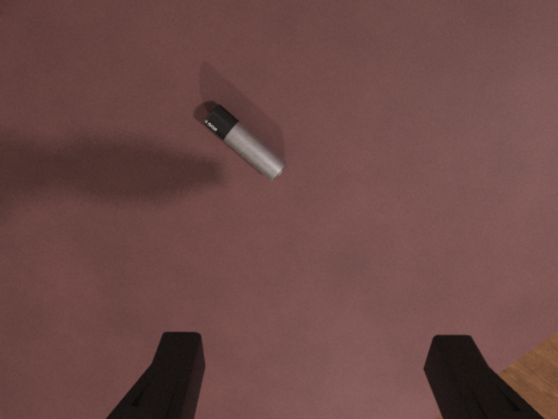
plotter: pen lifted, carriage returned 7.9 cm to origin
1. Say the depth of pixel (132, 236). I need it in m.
I'd say 0.245 metres.
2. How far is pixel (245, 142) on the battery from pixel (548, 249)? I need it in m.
Estimated: 0.191 metres.
